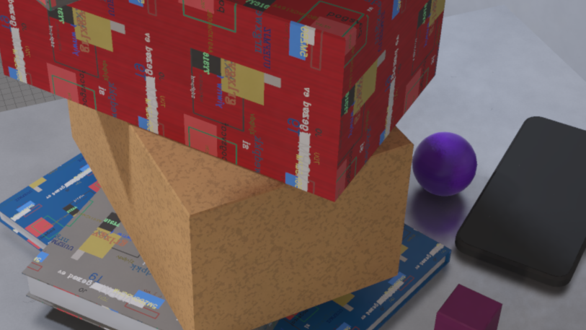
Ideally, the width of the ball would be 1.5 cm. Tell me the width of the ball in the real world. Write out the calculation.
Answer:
Depth ≈ 65.6 cm
Endpoints: (415, 178), (473, 149)
Size in the image = √((473 − 415)² + (178 − 149)²) = 65 px
Focal length ≈ 1070 px
Physical size = depth × size in the image ÷ focal length = 65.6 × 65 ÷ 1070 = 4.0 cm
